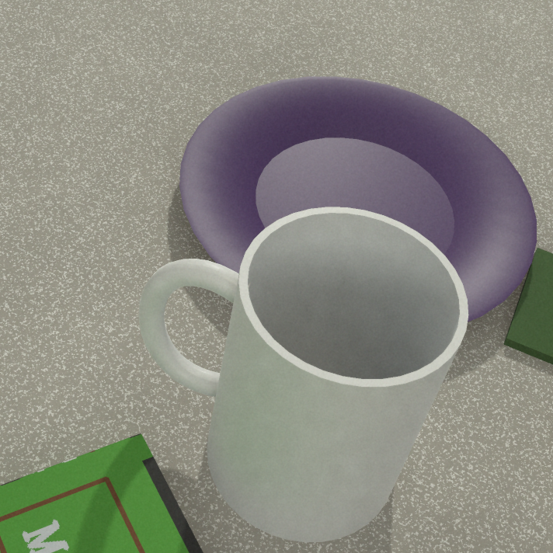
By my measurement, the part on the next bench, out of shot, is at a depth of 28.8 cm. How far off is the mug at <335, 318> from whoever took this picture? Roughly 42.4 cm from the viewpoint.
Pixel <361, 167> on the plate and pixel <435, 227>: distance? 5.3 cm
